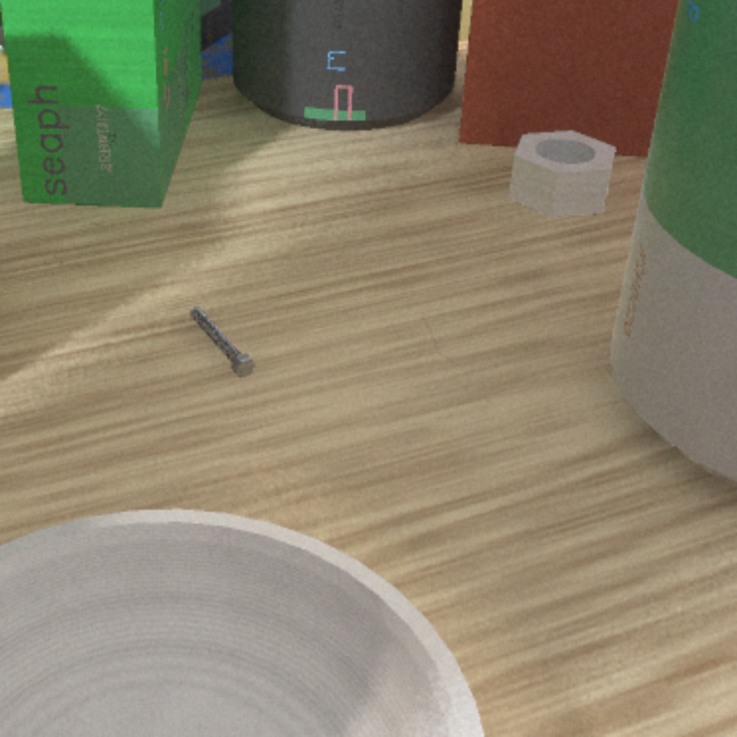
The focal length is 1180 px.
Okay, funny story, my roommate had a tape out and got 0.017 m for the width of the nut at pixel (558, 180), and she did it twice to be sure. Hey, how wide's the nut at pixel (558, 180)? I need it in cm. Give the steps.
Real span ≈ 1.7 cm (from the question)
Answer: 1.7 cm
